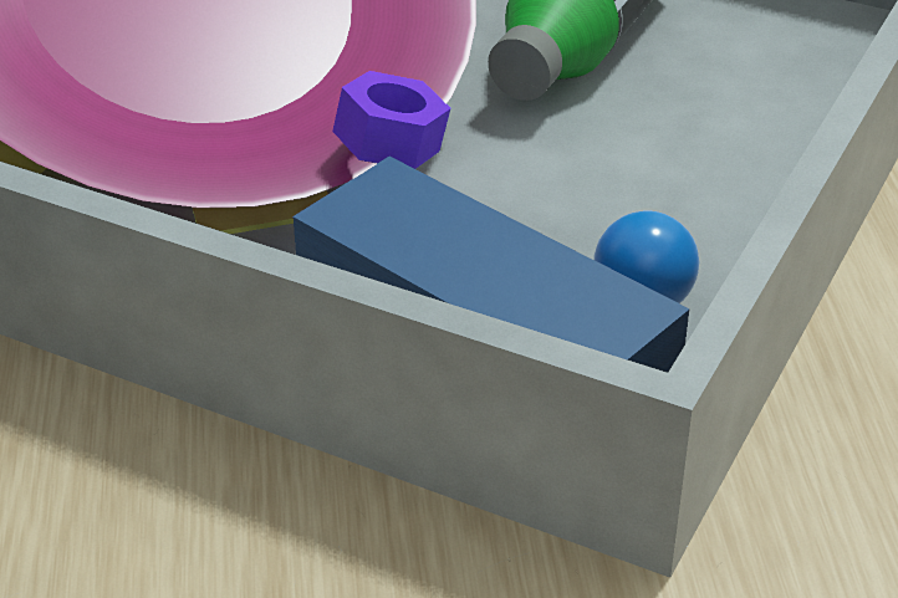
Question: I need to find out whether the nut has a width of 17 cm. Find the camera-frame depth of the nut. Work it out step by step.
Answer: Actual size ≈ 4.3 cm
Opposite edges: (338, 110), (444, 131)
Size in pixels = √((444 - 338)² + (131 - 110)²) = 108 px
Focal length ≈ 1680 px
Depth = focal length · actual size / size in pixels = 1680 · 4.3 / 108 = 66.9 cm
